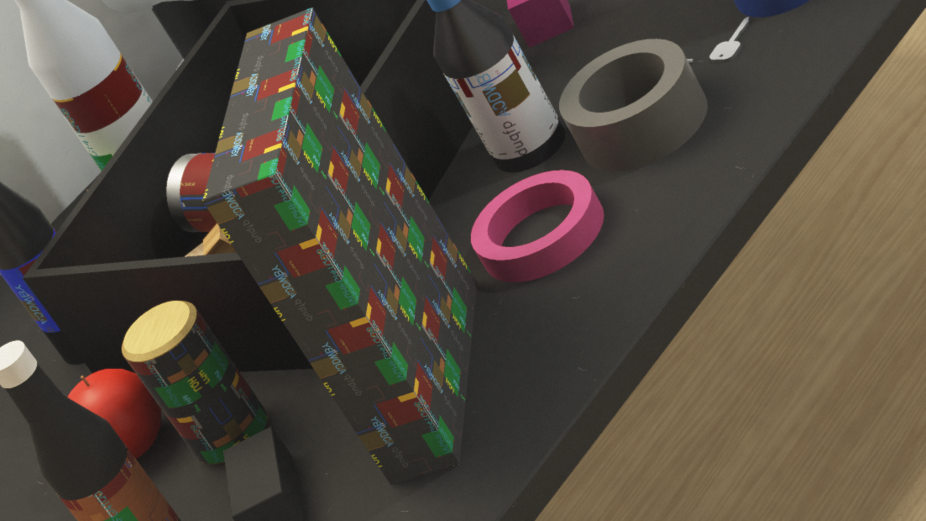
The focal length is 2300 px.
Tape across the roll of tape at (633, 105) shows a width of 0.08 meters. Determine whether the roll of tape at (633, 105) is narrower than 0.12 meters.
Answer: Yes
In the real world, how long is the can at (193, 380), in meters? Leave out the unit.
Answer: 0.09
